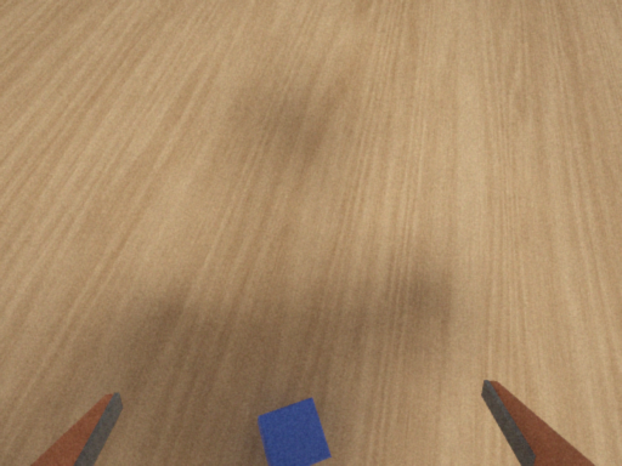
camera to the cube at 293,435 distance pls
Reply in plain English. It's about 13.4 cm away.
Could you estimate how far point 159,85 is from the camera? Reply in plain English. I'd estimate 23.5 cm.
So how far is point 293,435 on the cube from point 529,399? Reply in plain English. About 10.4 cm apart.
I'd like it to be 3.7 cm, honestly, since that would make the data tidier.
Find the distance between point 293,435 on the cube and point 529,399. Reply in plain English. Straight line: 10.4 cm.
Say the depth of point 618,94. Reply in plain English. It's roughly 29.2 cm from the lens.
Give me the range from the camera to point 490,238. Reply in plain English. Roughly 21.1 cm from the viewpoint.
